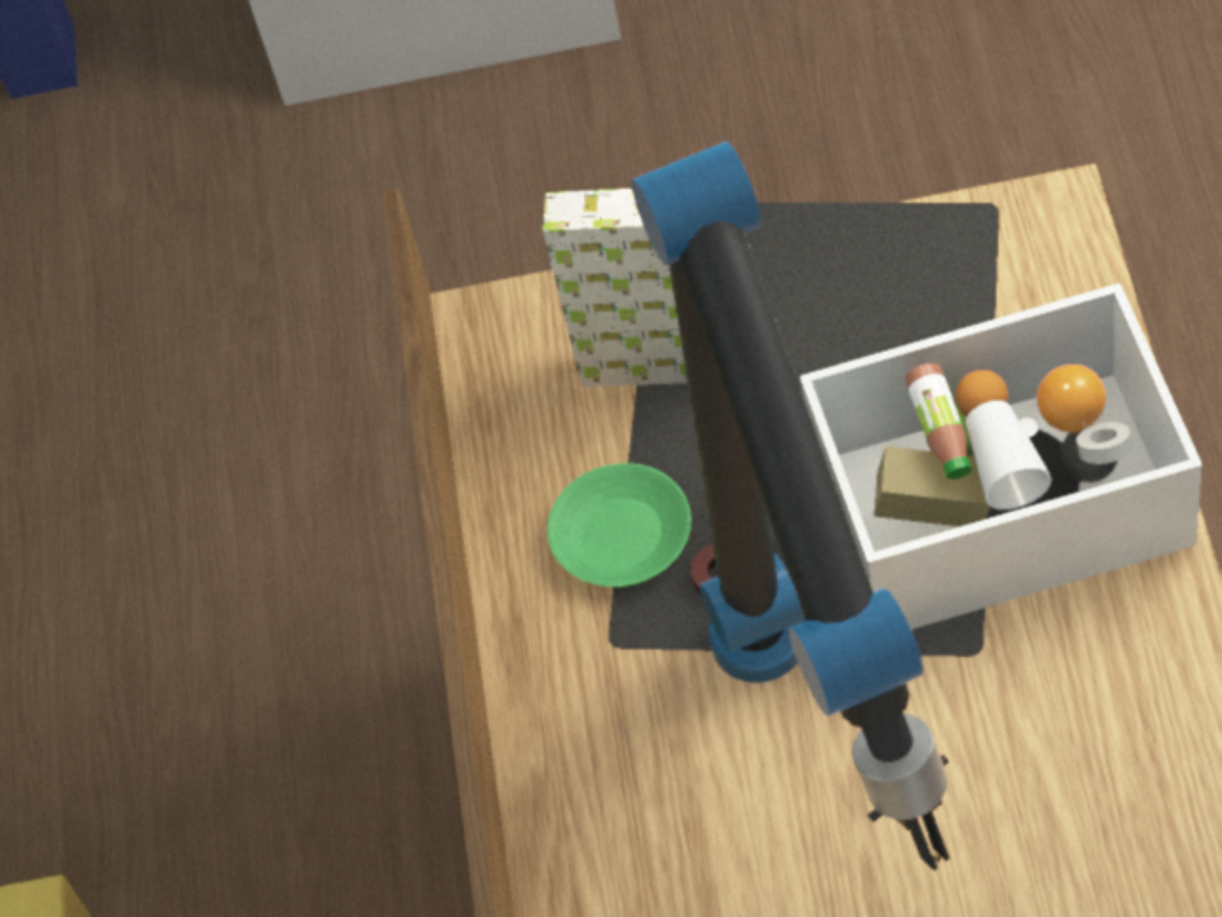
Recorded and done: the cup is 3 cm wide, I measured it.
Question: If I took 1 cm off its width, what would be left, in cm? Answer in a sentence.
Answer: It works out to 2 cm.

